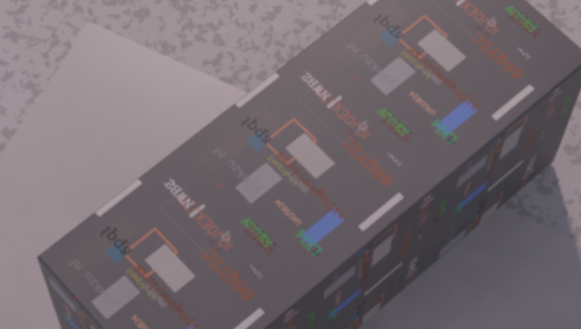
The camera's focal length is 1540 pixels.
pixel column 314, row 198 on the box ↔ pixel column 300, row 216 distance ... 0.8cm
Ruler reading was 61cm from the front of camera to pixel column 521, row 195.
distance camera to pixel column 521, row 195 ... 61cm
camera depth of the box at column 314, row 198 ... 51.6cm
